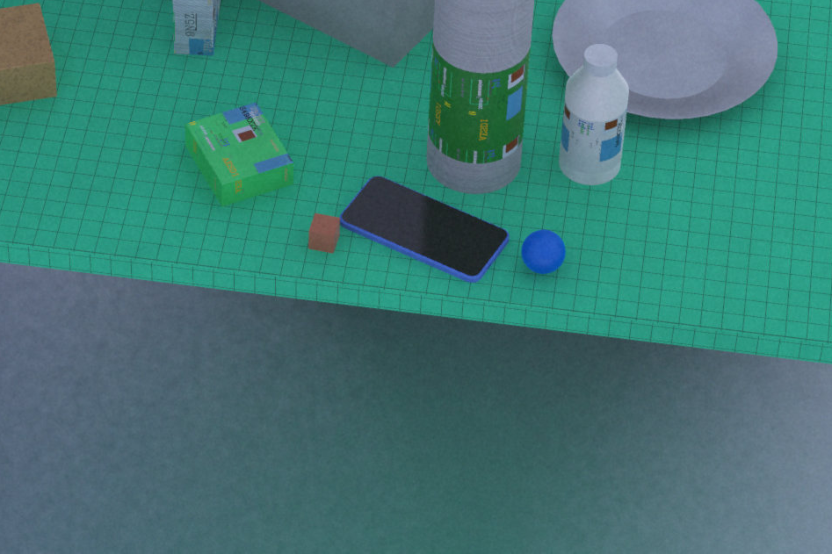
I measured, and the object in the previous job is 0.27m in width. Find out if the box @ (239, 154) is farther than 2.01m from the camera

Yes.

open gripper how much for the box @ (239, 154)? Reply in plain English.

roughly 0.08m

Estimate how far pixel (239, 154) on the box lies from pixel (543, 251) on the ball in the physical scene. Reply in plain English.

That's roughly 0.3m.

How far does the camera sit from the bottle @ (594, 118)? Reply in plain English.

Its depth is about 3.05m.

